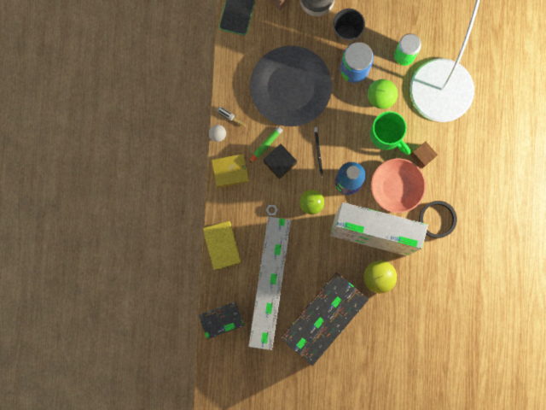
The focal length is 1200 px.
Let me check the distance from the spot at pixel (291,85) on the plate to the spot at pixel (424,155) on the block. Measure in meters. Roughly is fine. 0.4
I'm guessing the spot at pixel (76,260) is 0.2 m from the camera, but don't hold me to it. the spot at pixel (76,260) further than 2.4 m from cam yes
